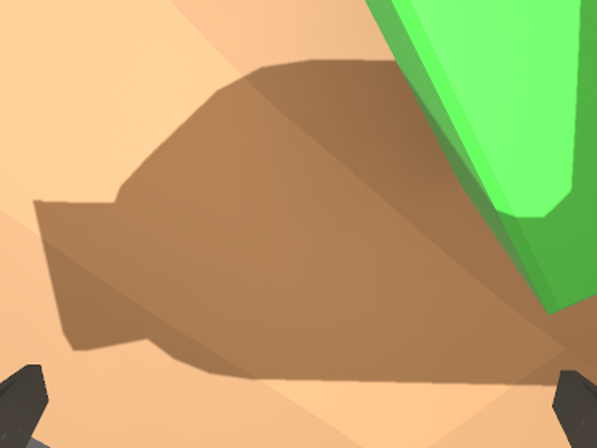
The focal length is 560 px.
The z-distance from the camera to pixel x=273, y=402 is 0.13 metres.
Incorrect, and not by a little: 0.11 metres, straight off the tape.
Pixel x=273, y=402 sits 0.11 metres from the camera.
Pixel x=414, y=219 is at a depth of 0.09 metres.
